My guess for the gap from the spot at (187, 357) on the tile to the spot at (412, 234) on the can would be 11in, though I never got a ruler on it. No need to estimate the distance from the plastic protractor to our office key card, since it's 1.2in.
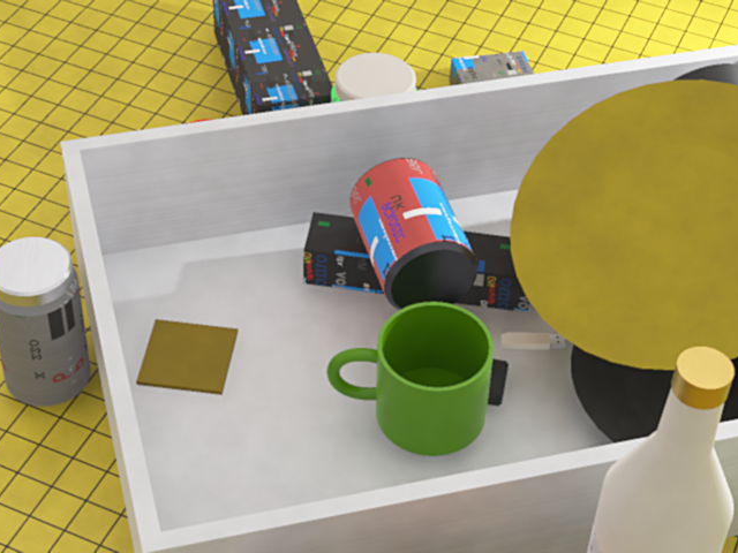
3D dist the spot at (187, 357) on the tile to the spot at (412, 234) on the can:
8.1in
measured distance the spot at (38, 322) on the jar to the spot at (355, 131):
12.5in
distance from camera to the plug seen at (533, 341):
48.1in
